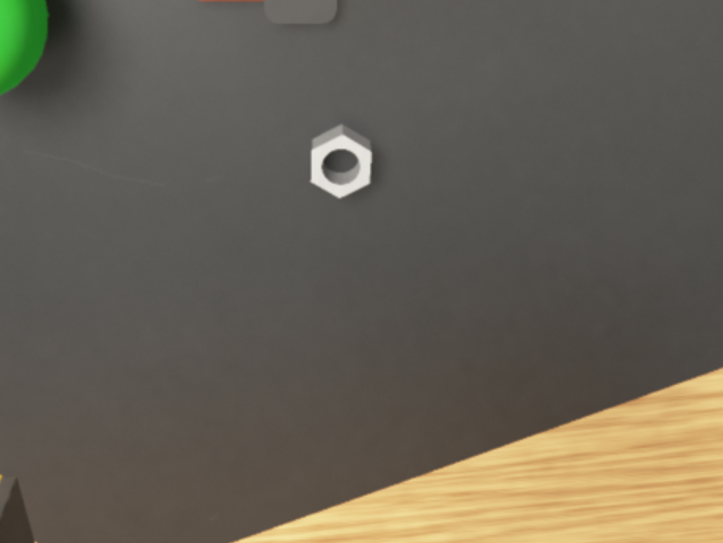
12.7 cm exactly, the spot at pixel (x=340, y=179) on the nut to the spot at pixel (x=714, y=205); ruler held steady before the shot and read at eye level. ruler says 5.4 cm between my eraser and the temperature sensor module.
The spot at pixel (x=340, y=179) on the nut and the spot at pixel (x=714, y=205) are 12.7 cm apart.
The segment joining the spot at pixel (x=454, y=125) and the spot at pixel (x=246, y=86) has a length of 6.8 cm.
